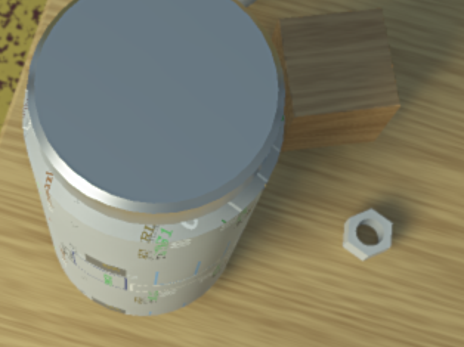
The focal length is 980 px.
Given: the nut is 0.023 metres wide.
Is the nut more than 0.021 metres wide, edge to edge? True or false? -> true
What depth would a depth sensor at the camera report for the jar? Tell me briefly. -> It's 0.278 metres away.
